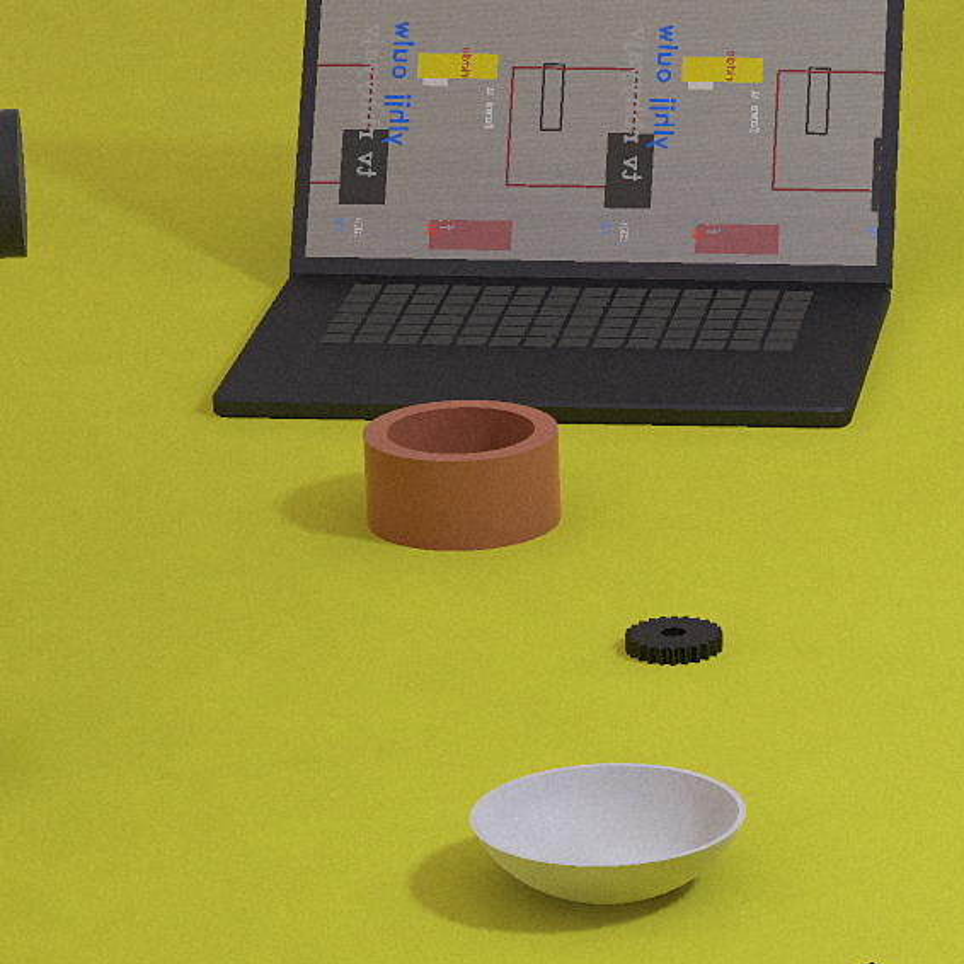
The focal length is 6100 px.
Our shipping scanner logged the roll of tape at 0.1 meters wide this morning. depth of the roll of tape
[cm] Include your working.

True size ≈ 10.0 cm (given)
Edges: (364, 479), (558, 471)
Apparent size = √((558 − 364)² + (479 − 471)²) = 194 px
Depth = focal length × true size ÷ apparent size = 6100 × 10.0 ÷ 194 = 314.4 cm
